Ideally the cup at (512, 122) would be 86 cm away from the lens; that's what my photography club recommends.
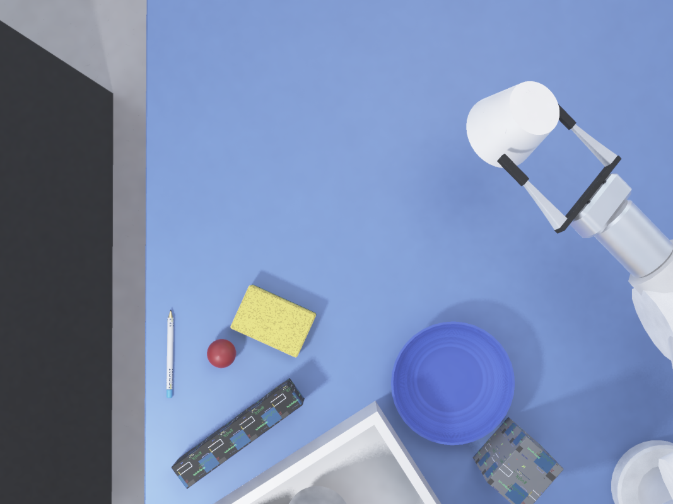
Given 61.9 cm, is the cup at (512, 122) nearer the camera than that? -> No
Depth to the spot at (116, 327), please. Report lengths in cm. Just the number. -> 207.8
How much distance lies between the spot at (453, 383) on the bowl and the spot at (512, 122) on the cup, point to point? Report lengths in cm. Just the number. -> 41.9
